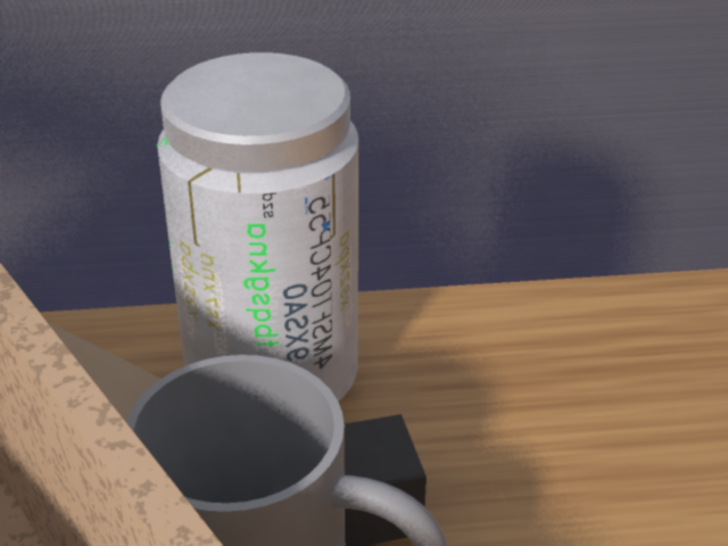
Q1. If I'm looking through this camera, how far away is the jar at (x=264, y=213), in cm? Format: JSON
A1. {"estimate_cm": 39.5}

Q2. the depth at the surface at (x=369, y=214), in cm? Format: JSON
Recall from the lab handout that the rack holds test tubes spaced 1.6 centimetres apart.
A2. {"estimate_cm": 95}

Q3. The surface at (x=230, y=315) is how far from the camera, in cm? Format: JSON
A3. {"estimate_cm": 42.4}

